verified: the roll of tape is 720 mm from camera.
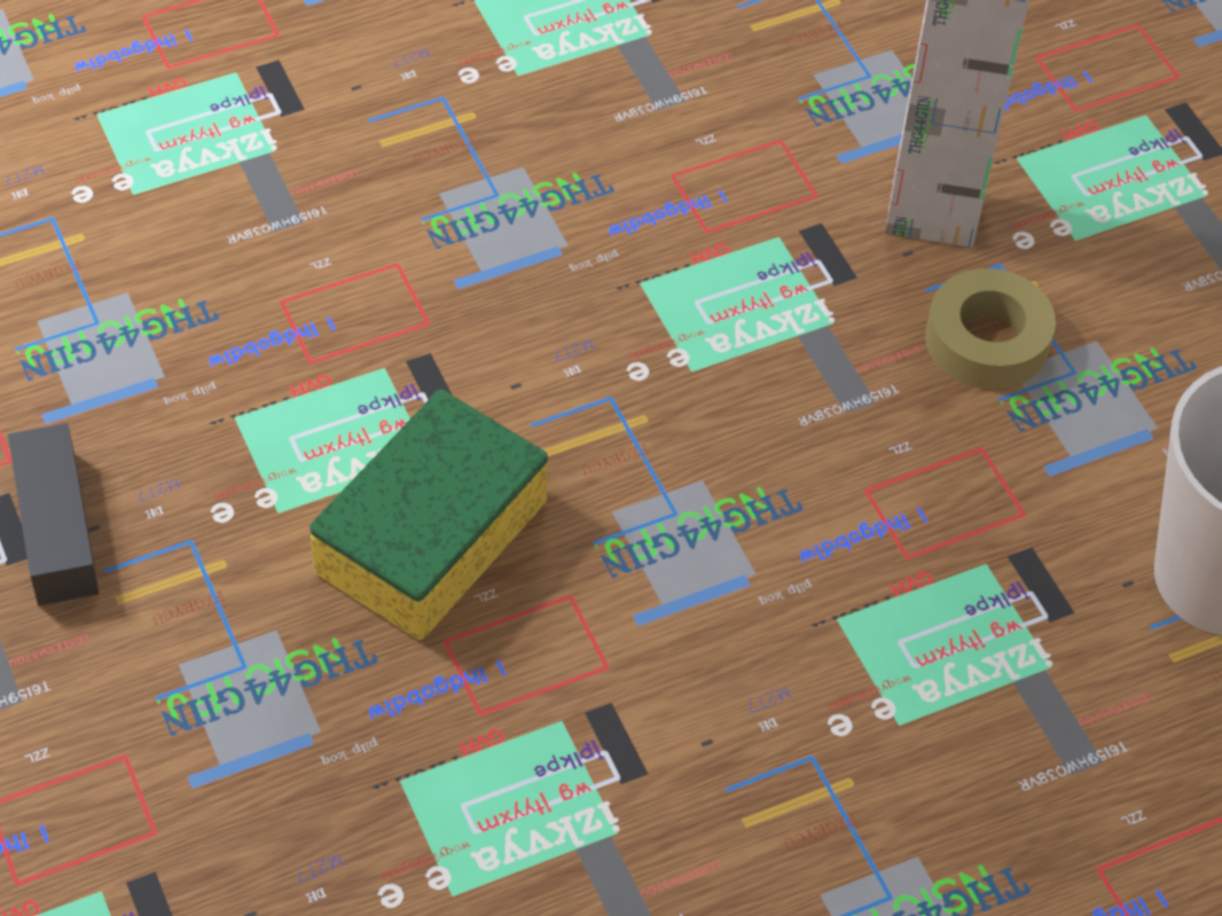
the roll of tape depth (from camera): 720 mm
